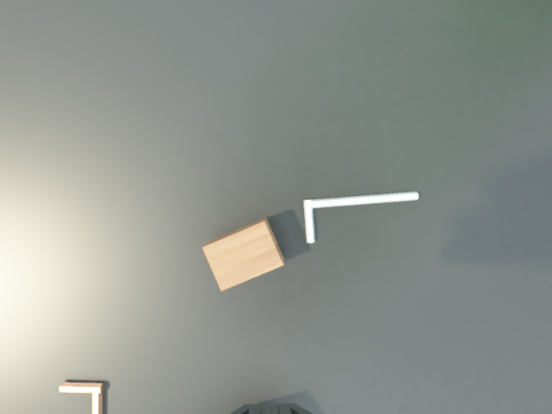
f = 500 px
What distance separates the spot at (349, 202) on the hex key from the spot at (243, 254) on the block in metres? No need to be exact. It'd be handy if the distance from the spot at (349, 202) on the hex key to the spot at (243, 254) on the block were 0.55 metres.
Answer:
approx. 0.06 metres
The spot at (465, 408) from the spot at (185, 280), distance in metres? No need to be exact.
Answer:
approx. 0.15 metres
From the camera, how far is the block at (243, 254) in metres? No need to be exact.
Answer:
approx. 0.23 metres
